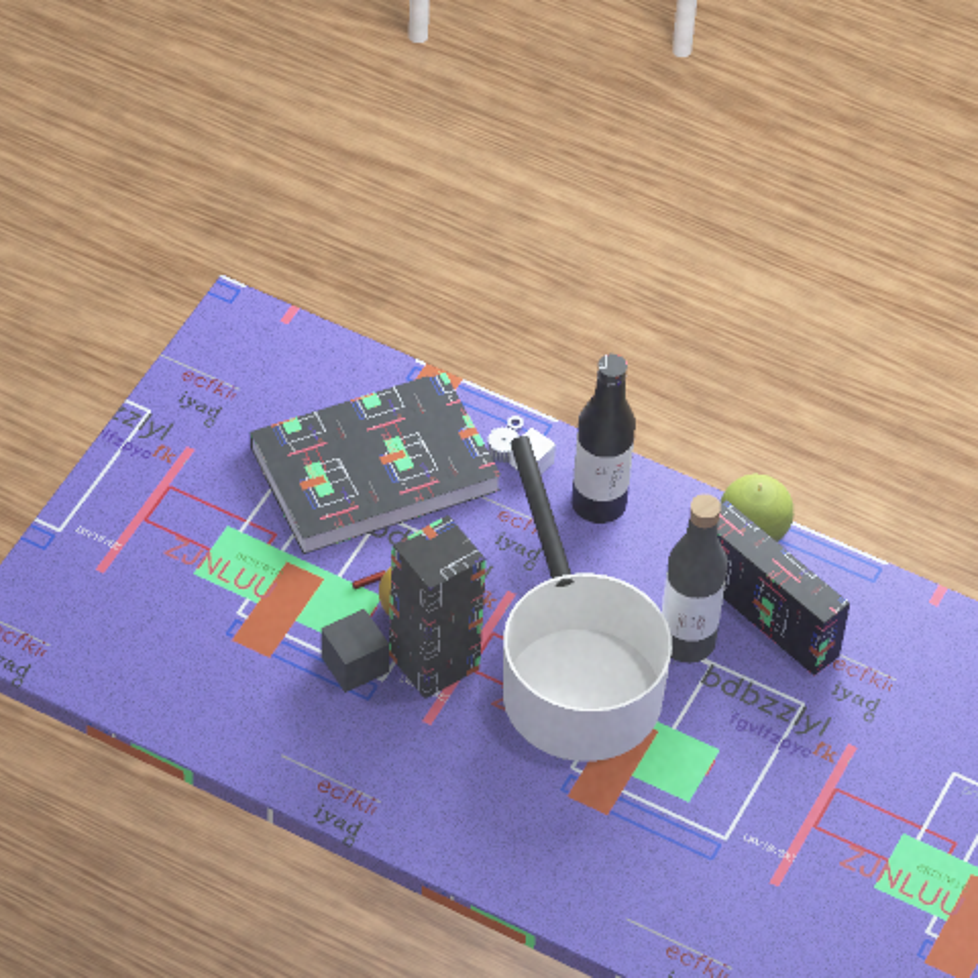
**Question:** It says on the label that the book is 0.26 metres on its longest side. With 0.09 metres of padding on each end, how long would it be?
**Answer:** 0.44 metres.

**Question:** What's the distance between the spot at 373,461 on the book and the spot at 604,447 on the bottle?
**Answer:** 0.3 metres.

